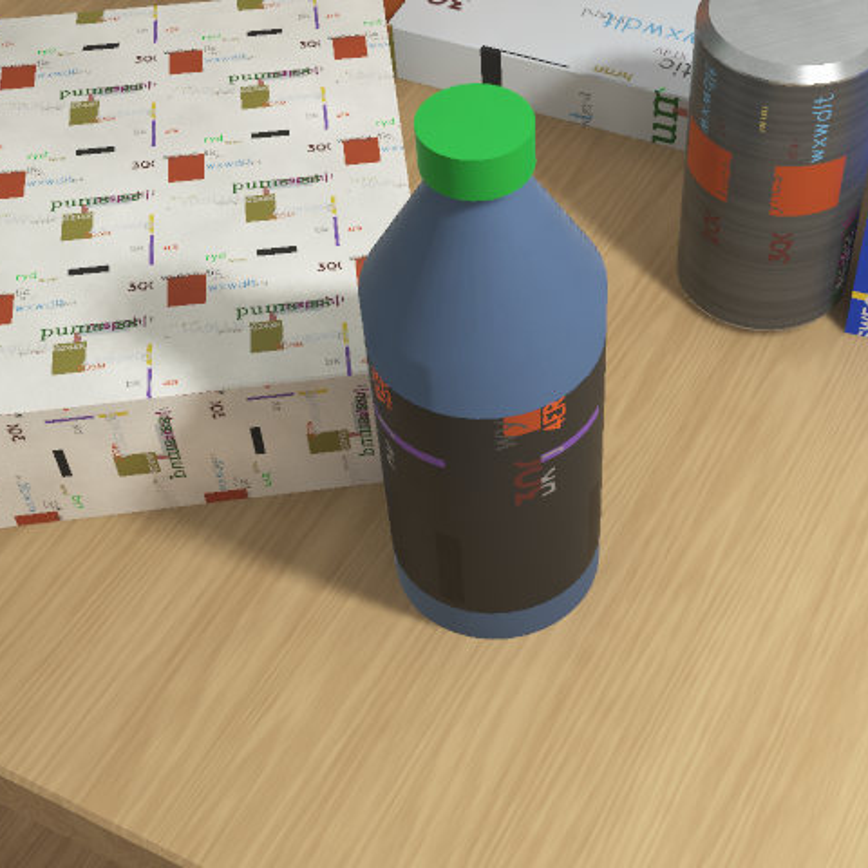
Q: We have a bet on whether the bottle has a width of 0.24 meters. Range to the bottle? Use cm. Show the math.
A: Real span ≈ 6.5 cm
Opposite edges: (367, 361), (604, 361)
Apparent span = 604 − 367 = 237 px
Focal length ≈ 1580 px
Depth = focal length × real span ÷ apparent span = 1580 × 6.5 ÷ 237 = 43.3 cm
